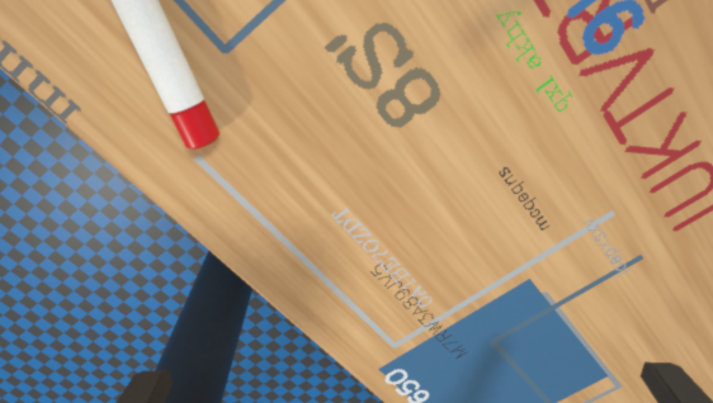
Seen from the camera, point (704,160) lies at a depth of 6.3 inches.
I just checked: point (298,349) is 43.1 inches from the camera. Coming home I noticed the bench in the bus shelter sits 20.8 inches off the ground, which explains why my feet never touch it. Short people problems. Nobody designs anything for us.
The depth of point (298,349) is 43.1 inches.
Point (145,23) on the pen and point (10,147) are 36.2 inches apart.
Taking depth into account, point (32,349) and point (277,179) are 46.4 inches apart.
